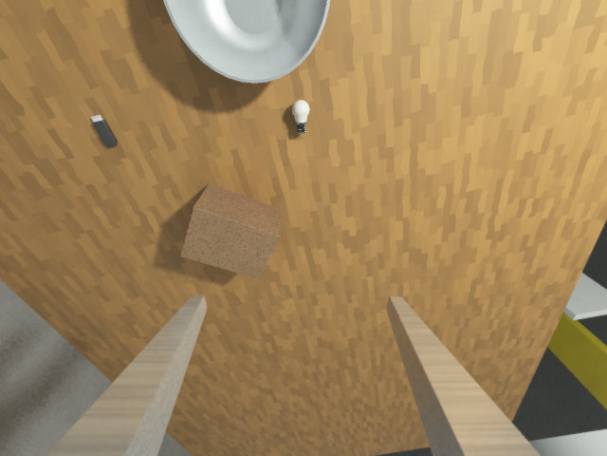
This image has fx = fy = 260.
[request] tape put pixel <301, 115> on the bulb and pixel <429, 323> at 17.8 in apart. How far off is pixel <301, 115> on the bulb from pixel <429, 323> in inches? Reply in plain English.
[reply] I get 17.8 in.
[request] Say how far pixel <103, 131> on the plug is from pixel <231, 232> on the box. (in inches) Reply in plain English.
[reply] It comes to 7.1 in.
